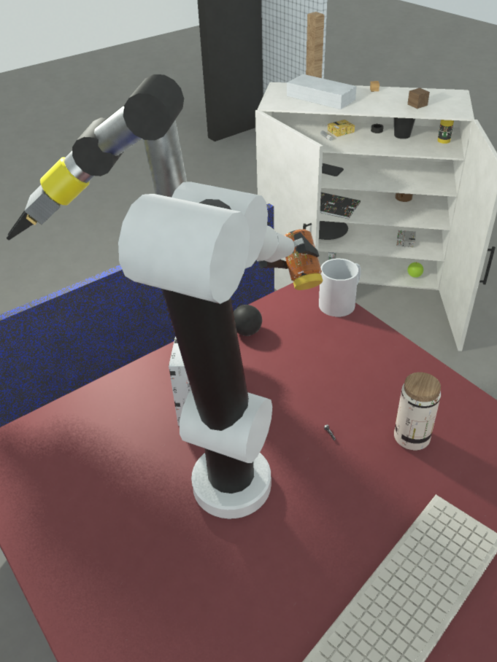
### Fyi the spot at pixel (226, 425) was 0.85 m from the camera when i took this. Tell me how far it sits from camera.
0.85 m.

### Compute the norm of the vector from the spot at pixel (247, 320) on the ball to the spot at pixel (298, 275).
0.228 m.

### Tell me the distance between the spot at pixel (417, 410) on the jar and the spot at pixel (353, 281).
0.361 m.

